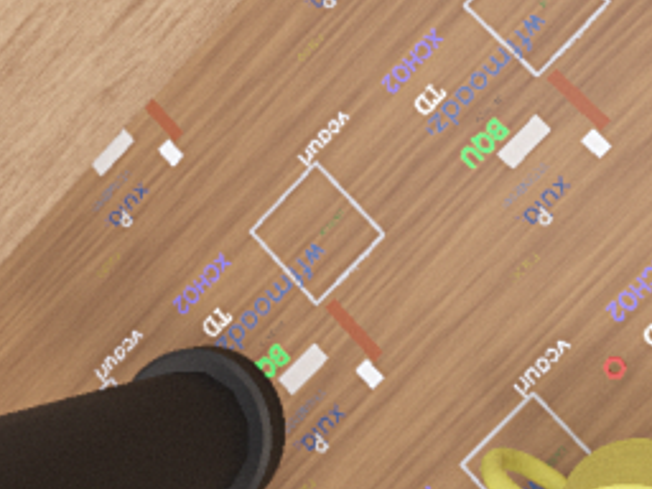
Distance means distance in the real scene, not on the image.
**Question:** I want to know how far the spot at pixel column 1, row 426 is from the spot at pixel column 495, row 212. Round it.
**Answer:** 24 cm.

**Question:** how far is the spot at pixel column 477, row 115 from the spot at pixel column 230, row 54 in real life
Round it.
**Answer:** 15 cm.

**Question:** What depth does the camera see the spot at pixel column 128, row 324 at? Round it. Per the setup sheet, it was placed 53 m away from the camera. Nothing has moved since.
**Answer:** It looks closer to 53 cm, so I'd double-check that 53 m.

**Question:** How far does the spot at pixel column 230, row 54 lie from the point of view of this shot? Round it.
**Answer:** 51 cm.

